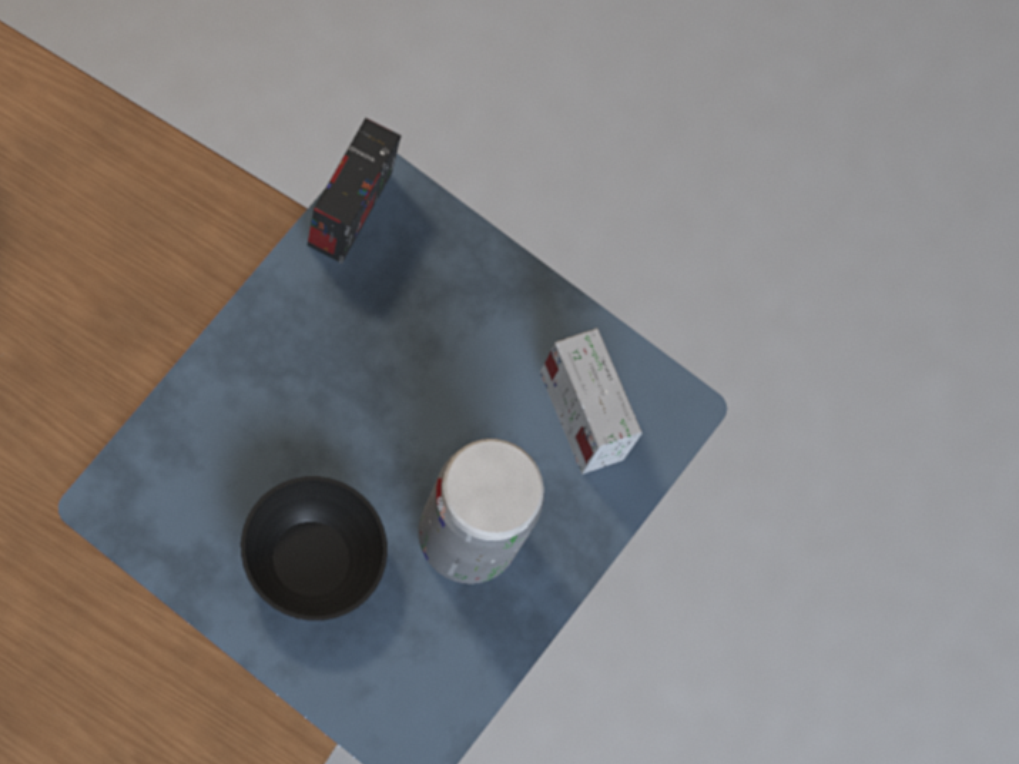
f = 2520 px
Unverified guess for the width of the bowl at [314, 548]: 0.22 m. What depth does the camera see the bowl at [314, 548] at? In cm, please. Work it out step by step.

Physical size ≈ 9.7 cm
Endpoints: (241, 548), (386, 548)
Size in pixels = 386 - 241 = 145 px
Distance = focal length × physical size / size in pixels = 2520 × 9.7 / 145 = 168.6 cm
